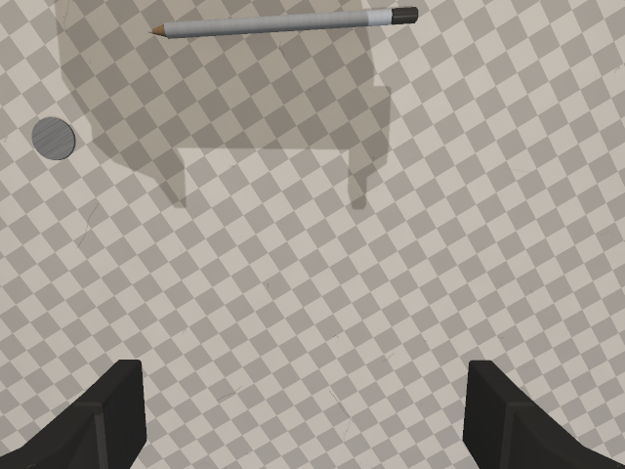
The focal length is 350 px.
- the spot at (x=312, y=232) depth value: 0.201 metres
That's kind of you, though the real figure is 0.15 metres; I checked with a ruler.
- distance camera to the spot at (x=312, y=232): 0.15 metres
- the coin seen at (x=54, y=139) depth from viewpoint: 0.141 metres
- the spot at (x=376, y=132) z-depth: 0.144 metres
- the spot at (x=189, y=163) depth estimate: 0.145 metres
